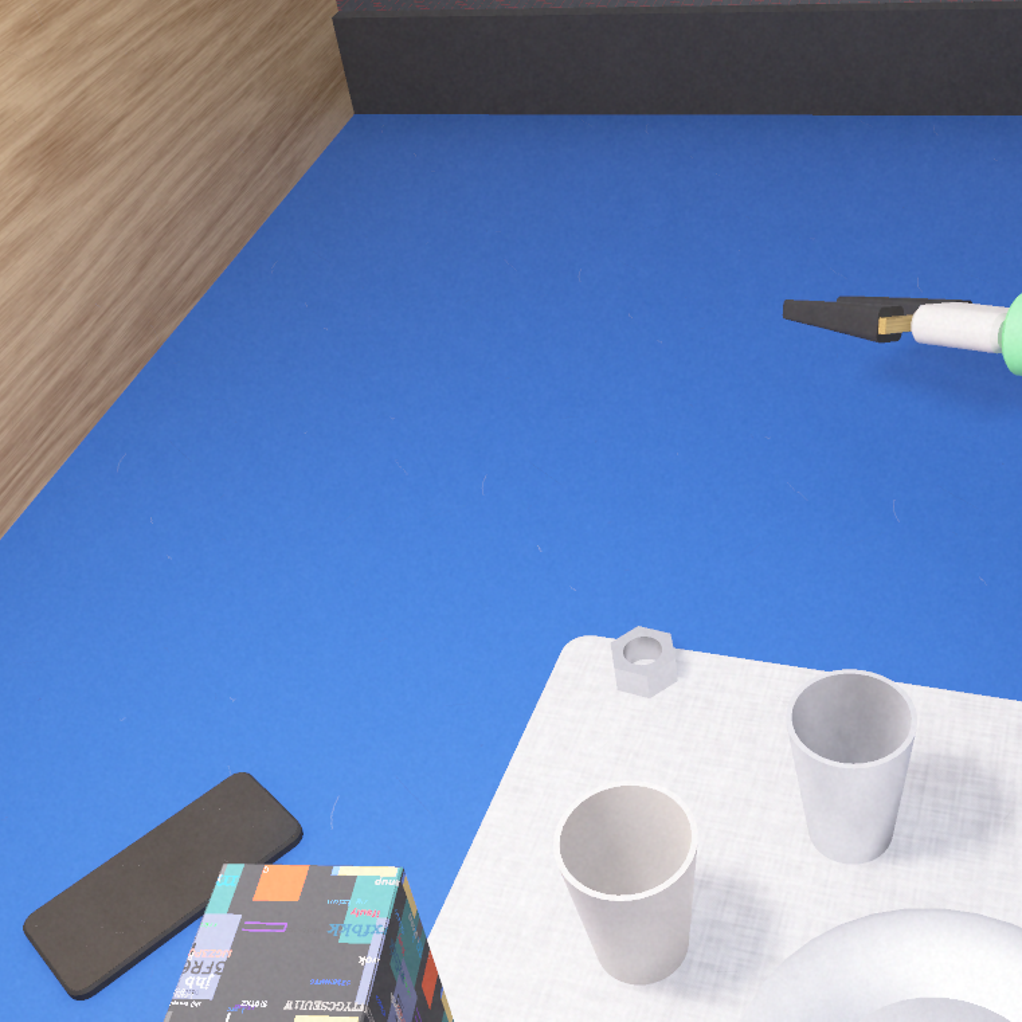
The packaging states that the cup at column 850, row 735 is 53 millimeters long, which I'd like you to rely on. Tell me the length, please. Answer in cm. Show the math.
Actual size ≈ 5.3 cm (your figure)
Answer: 5.3 cm
